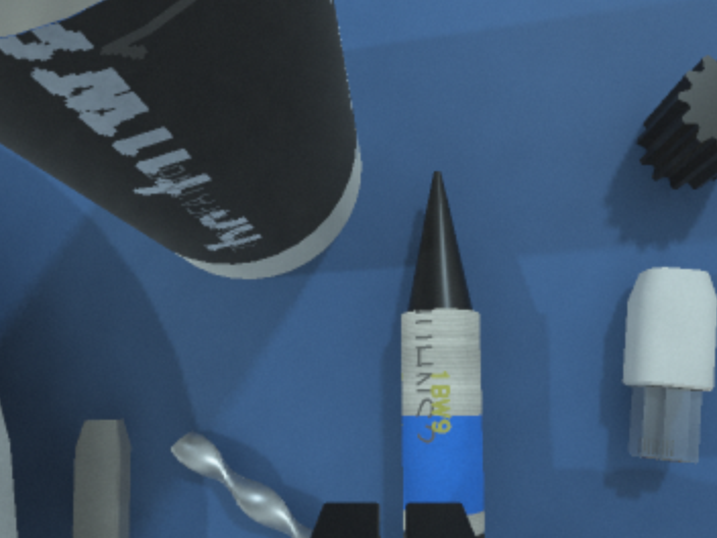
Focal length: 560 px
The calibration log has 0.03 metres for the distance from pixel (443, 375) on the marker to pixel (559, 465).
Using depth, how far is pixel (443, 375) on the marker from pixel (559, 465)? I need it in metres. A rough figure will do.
0.03 metres

